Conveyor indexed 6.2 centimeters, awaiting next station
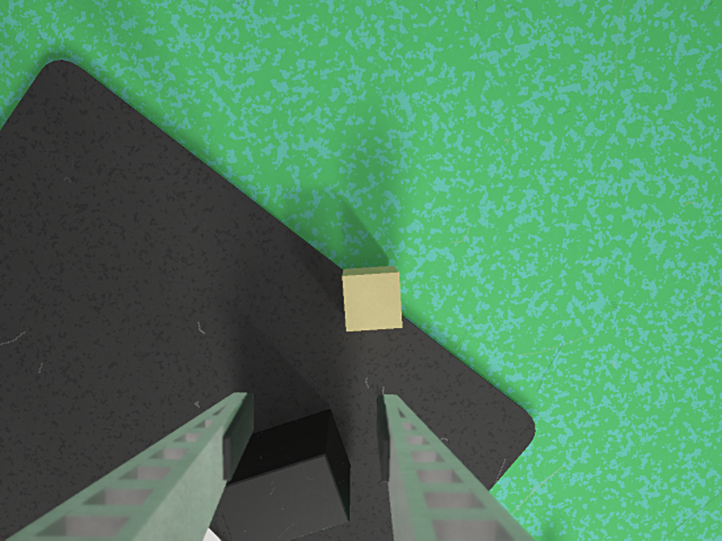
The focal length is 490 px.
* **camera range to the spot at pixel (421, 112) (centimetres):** 19.1
